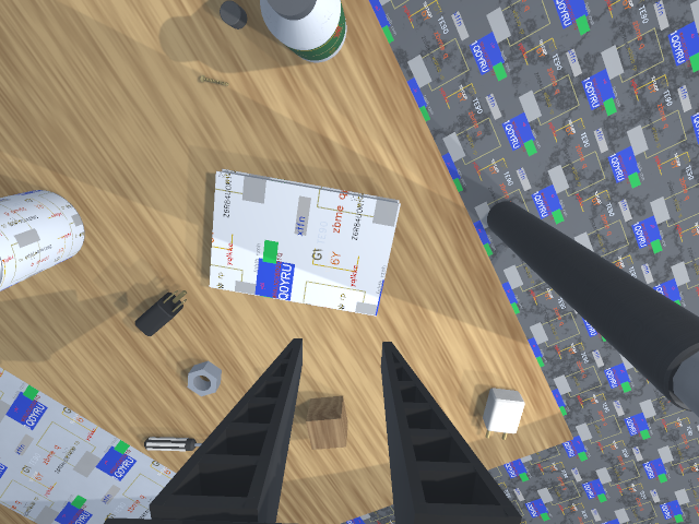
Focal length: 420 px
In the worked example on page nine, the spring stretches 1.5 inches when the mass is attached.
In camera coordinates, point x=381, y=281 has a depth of 16 inches.
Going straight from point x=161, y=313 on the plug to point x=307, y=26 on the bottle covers 12 inches.
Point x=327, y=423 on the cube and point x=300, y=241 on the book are 8 inches apart.
